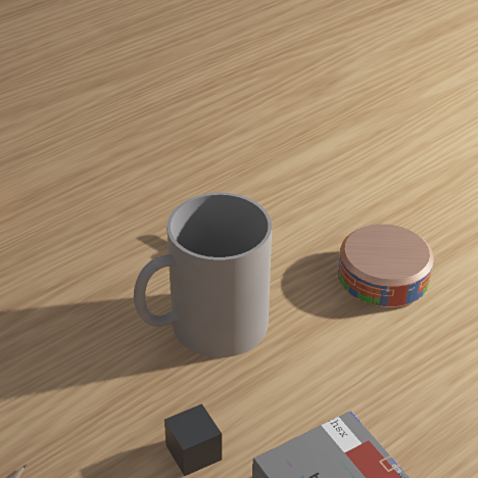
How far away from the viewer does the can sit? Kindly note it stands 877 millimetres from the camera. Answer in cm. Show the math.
Depth ≈ 87.7 cm (from the question)
No estimate is needed, so the answer is 87.7 cm.
